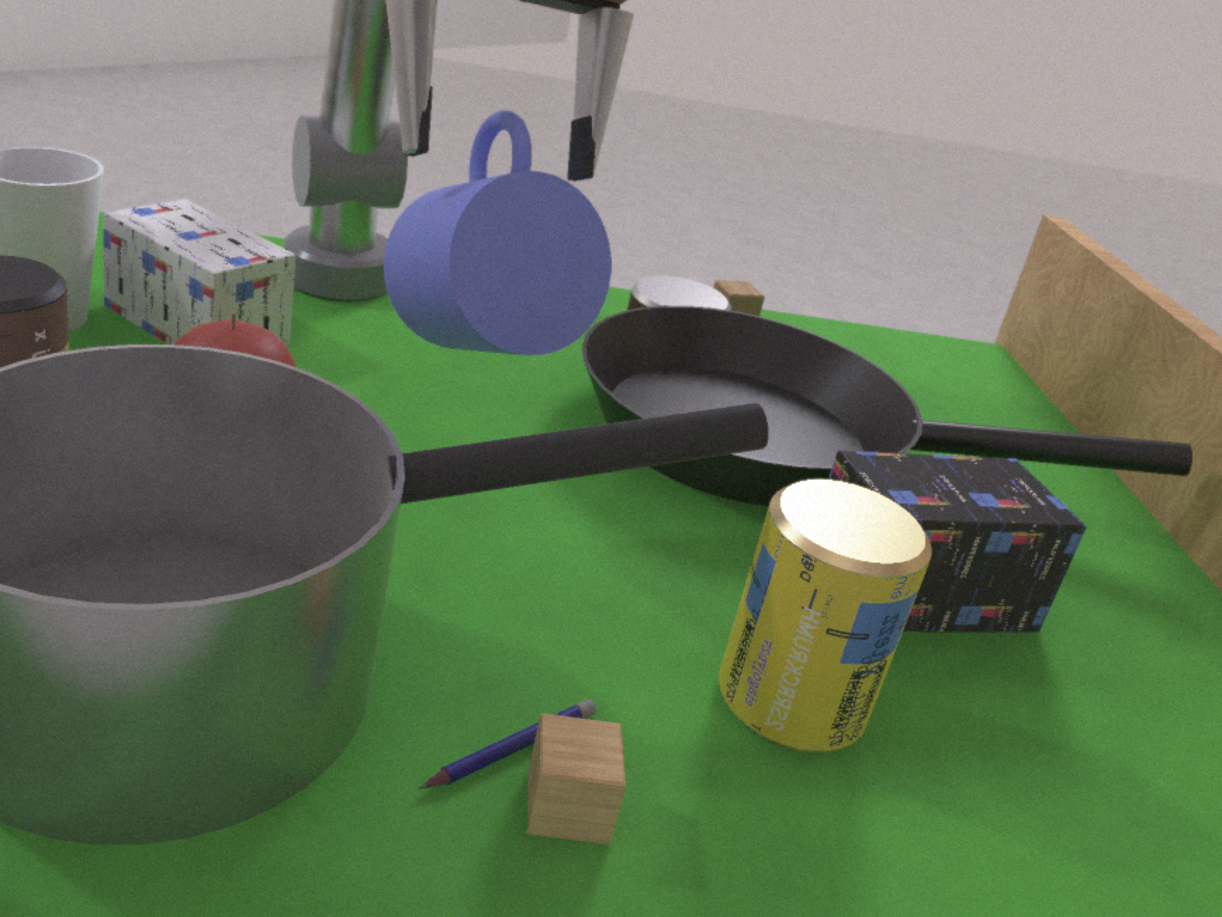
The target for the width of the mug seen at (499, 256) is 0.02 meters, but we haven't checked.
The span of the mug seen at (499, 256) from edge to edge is 0.11 meters.
